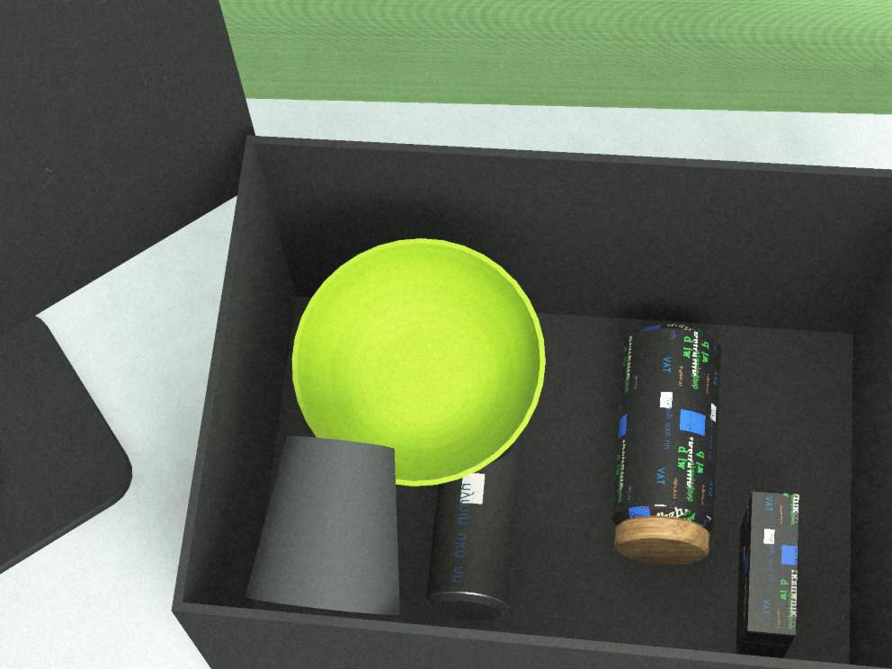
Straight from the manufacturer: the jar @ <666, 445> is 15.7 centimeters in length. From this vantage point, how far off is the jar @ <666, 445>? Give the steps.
True size = 15.7 cm, as given
Edge pixels: (660, 564), (675, 324)
Apparent size = √((675 - 660)² + (564 - 324)²) = 240 px
Focal length ≈ 1760 px
Distance = focal length × true size / apparent size = 1760 × 15.7 / 240 = 115.1 cm
